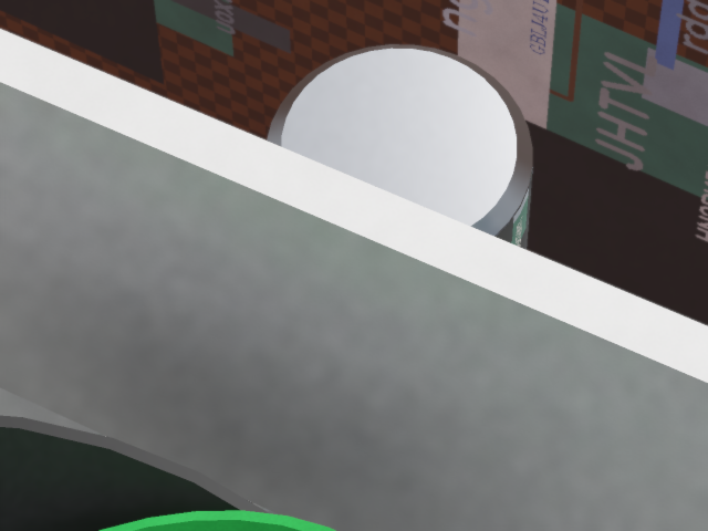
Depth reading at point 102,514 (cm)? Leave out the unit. 65.5
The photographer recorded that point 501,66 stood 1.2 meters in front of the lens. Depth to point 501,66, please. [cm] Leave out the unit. 120
